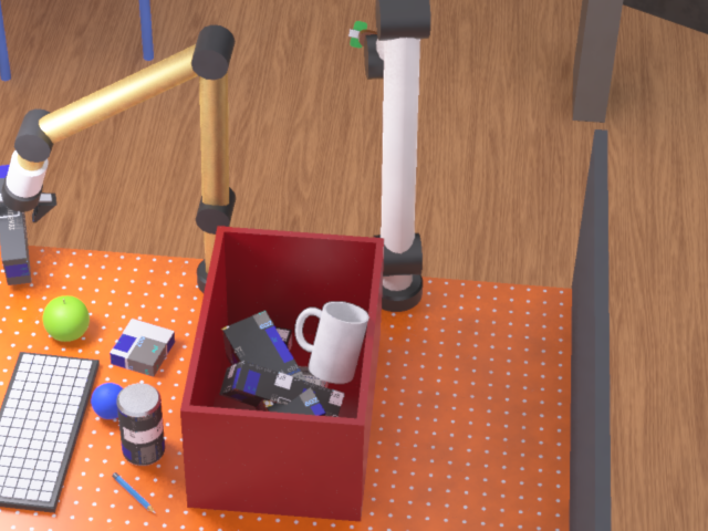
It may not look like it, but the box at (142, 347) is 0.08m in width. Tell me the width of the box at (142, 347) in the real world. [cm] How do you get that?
Physical span: about 8.0 cm (as stated)
Answer: 8.0 cm
